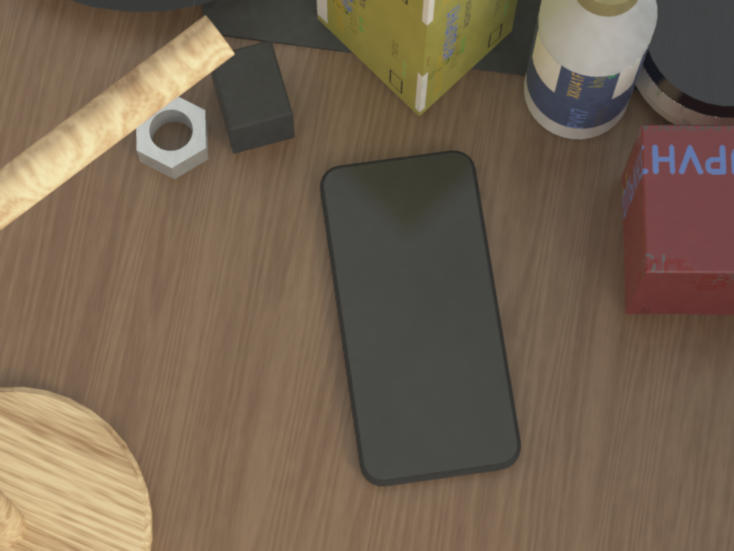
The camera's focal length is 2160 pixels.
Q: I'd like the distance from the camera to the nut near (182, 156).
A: 0.999m
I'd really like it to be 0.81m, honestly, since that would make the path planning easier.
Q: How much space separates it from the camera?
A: 0.999m
